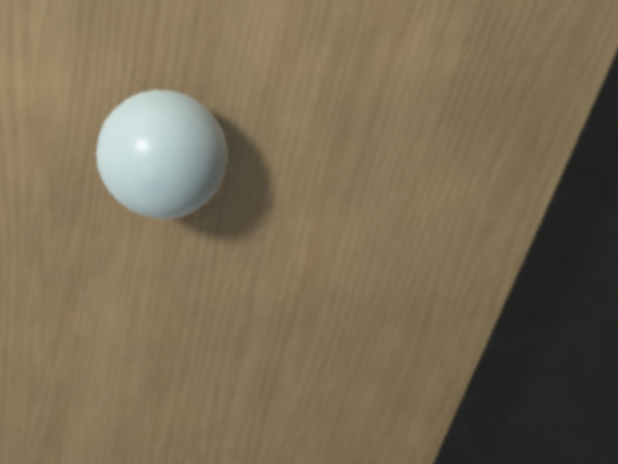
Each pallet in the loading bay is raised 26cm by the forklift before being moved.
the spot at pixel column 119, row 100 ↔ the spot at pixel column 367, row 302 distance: 12.4cm
